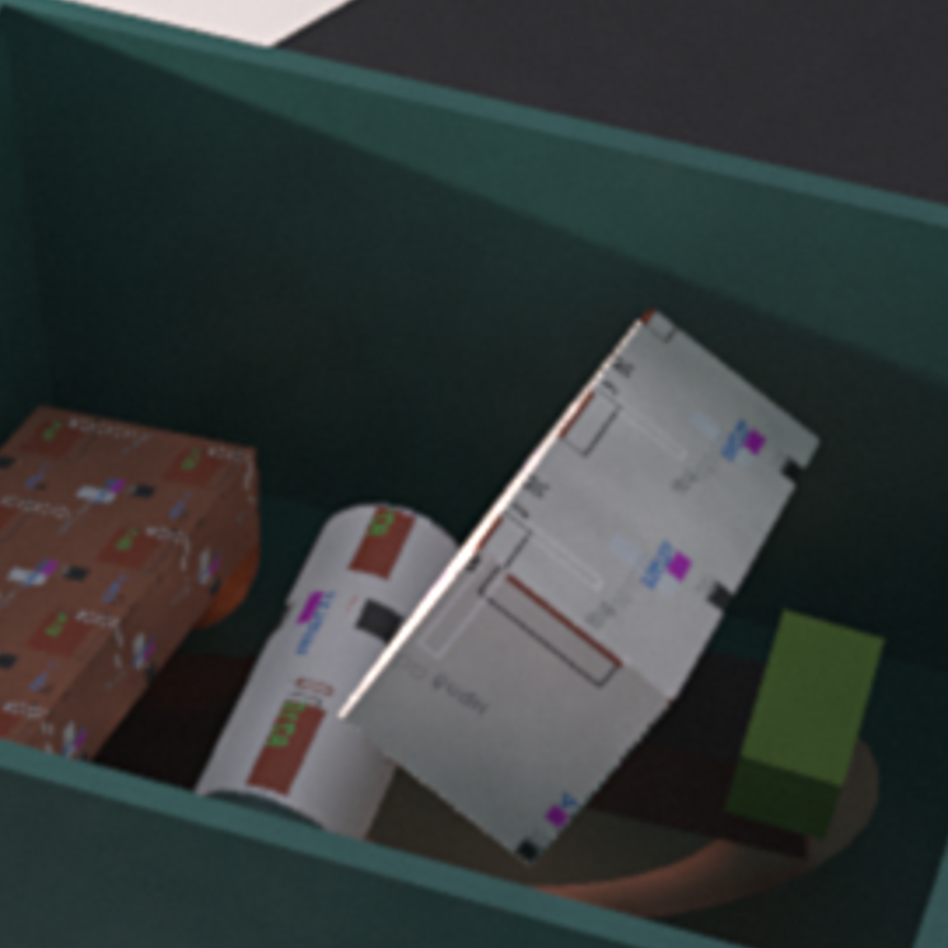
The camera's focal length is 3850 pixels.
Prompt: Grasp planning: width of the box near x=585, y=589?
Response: Roughly 7 centimeters

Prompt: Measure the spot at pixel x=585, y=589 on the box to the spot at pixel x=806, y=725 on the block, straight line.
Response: Roughly 10.9 centimeters

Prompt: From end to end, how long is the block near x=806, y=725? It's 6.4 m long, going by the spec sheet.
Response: I think there's been a mix-up: it looks like 6.4 centimeters, not 6.4 m.

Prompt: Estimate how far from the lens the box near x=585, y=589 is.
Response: Roughly 108.4 centimeters

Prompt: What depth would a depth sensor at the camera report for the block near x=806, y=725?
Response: Roughly 115.8 centimeters

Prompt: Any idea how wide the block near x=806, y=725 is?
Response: Roughly 3.1 centimeters

